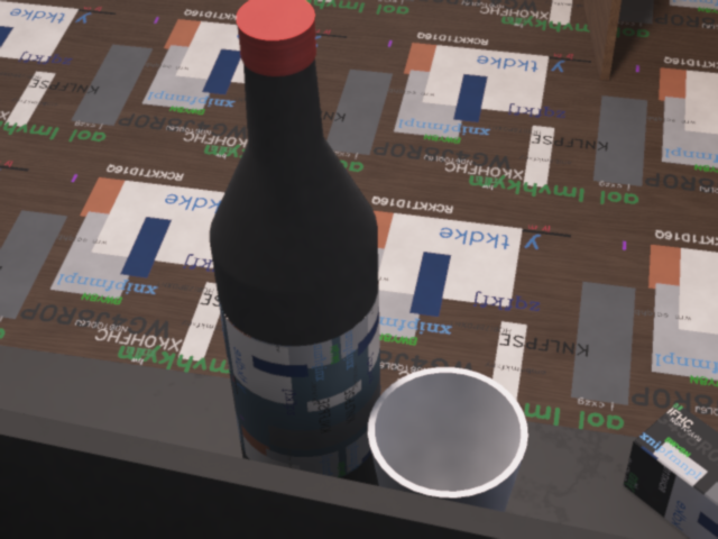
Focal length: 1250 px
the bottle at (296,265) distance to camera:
533 millimeters
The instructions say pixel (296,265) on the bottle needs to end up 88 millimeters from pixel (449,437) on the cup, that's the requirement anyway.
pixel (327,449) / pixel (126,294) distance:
1097 millimeters
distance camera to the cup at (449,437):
645 millimeters
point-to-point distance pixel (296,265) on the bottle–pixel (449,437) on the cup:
160 millimeters
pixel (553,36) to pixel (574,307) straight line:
593 millimeters
